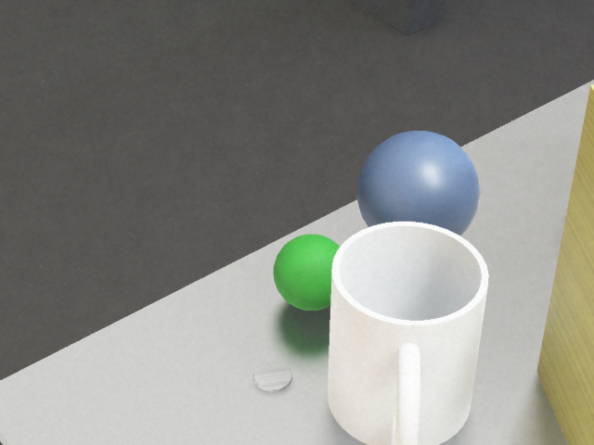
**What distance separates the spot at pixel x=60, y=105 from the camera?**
The range from the camera to the spot at pixel x=60, y=105 is 226.4 cm.

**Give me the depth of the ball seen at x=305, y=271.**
The camera is separated from the ball seen at x=305, y=271 by 63.4 cm.

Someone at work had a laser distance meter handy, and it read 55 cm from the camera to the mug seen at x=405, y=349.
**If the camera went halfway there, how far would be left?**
That would be 27.5 cm.

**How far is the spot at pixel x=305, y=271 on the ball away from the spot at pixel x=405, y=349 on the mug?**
A straight line from the spot at pixel x=305, y=271 on the ball to the spot at pixel x=405, y=349 on the mug would be 11.2 cm long.

